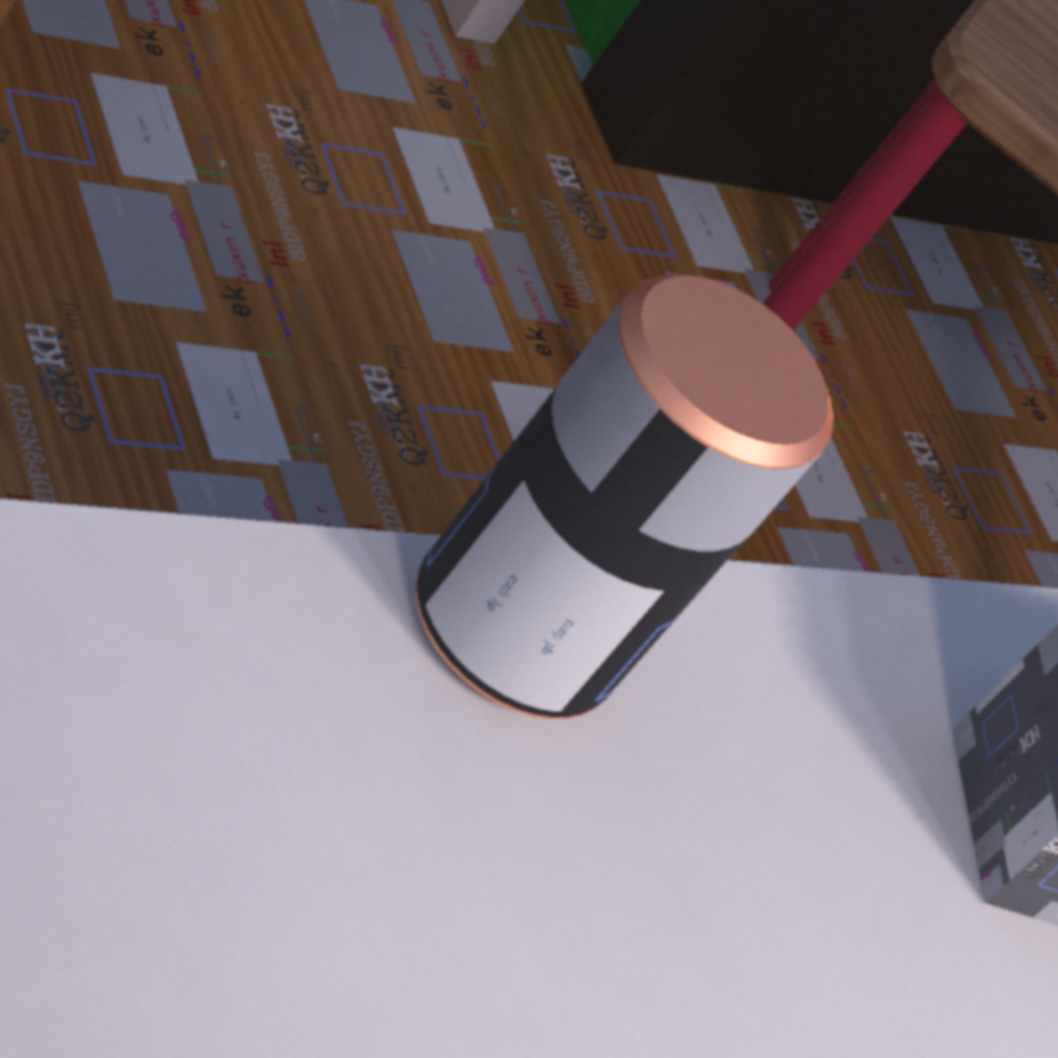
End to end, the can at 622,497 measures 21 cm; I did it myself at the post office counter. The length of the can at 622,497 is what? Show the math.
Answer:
Real span ≈ 21.0 cm (your figure)
There's nothing to calculate: the length is 21.0 cm.
